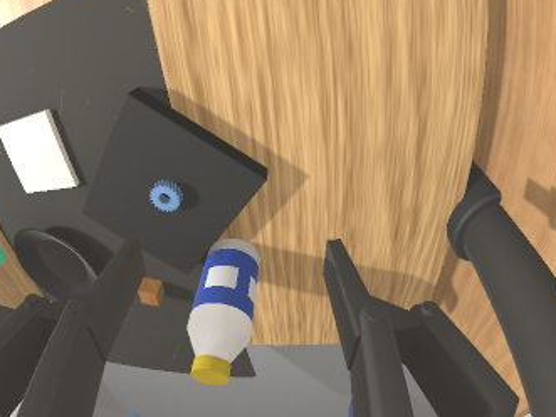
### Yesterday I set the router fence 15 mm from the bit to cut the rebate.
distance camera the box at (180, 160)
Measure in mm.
252 mm or so.

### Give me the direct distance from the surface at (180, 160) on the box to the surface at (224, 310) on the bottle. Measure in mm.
My estimate is 126 mm.

